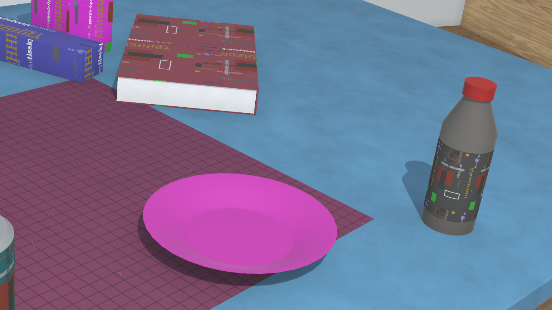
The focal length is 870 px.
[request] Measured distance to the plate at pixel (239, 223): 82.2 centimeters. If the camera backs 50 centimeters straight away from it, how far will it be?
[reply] 132.2 centimeters
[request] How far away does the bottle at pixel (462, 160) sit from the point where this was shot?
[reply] 82.6 centimeters
